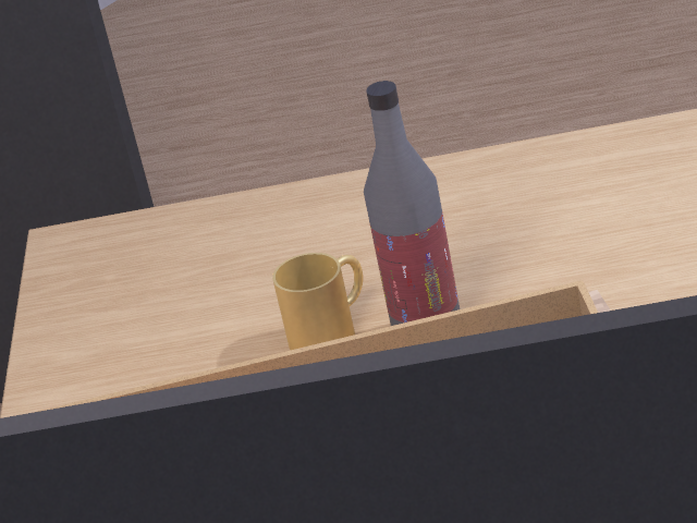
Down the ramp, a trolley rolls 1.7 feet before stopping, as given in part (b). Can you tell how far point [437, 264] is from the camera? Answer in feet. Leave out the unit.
6.9
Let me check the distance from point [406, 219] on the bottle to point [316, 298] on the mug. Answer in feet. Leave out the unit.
0.5
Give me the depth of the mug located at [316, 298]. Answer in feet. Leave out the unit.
7
